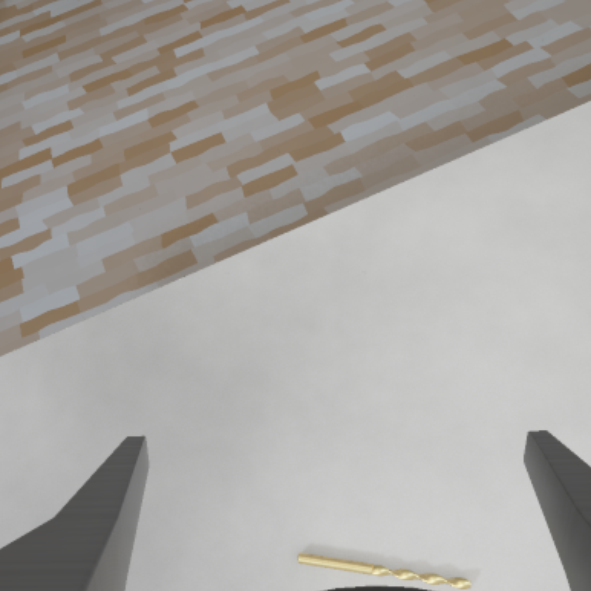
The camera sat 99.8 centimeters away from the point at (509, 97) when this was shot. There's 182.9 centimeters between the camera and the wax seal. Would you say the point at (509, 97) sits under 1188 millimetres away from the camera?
yes
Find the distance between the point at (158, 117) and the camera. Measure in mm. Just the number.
1100
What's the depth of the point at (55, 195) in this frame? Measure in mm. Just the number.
1039
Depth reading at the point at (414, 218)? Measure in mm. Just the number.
271
